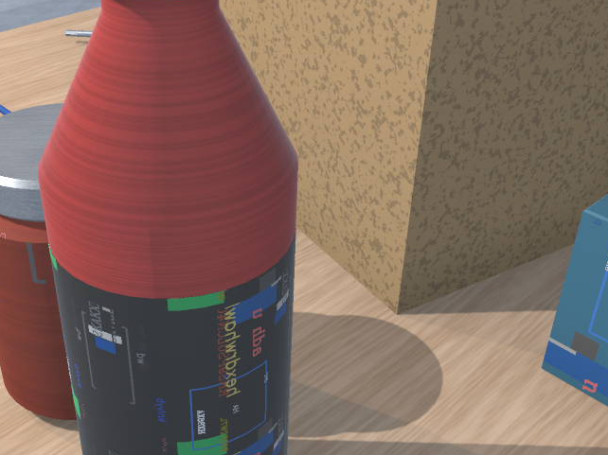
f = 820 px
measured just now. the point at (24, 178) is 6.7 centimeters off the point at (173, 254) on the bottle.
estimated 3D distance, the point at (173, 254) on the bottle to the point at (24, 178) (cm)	6.7
